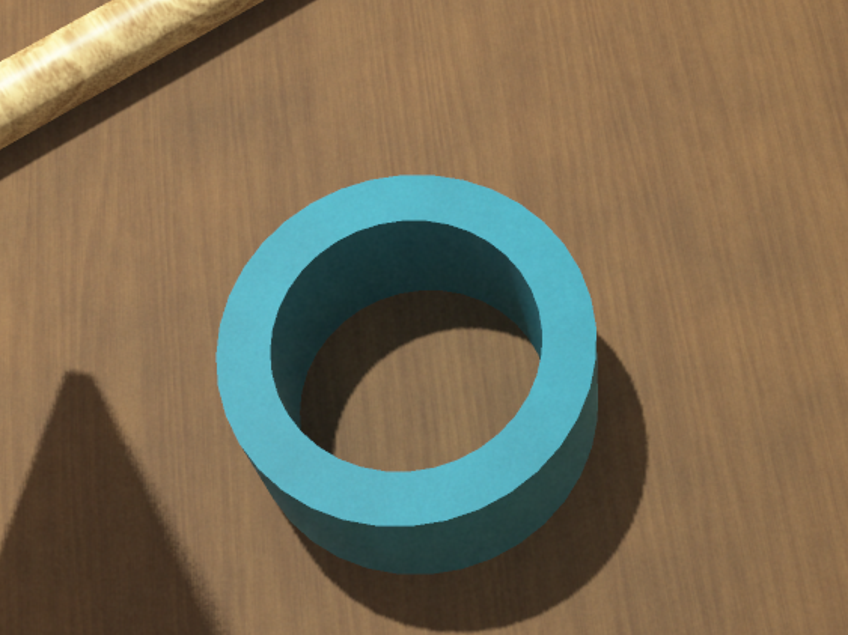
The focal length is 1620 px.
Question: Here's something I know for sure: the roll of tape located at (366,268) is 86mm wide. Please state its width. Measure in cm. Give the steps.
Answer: Real size: about 8.6 cm (from the question)
No estimate is needed, so the answer is 8.6 cm.
